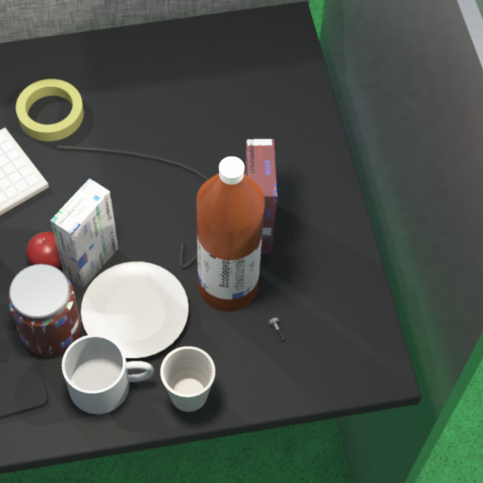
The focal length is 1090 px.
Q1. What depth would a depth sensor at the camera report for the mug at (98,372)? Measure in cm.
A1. 153 centimeters

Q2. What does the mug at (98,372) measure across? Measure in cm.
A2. 9 centimeters

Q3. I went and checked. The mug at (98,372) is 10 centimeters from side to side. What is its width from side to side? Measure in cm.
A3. 10 centimeters

